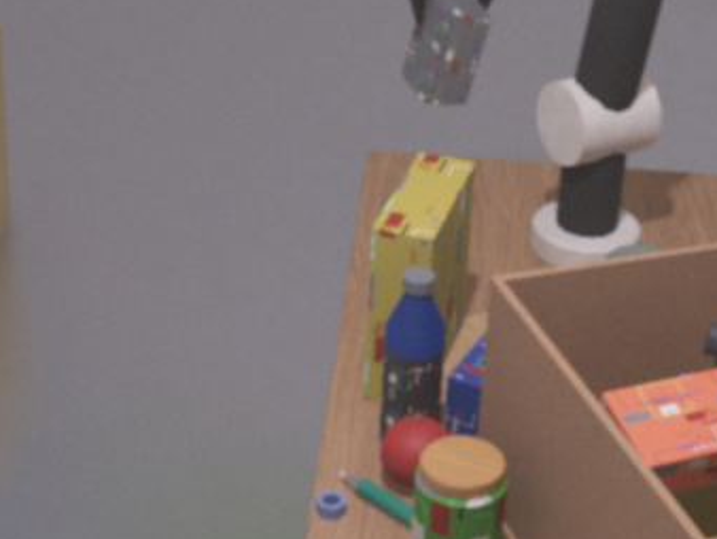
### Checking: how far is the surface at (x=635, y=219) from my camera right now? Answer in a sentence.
The distance between the lens and the surface at (x=635, y=219) is 7.1 feet.

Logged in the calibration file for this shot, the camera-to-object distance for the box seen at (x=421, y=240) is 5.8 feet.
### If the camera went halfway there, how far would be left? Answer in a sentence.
Going by the figure you gave, it's 2.9 feet.

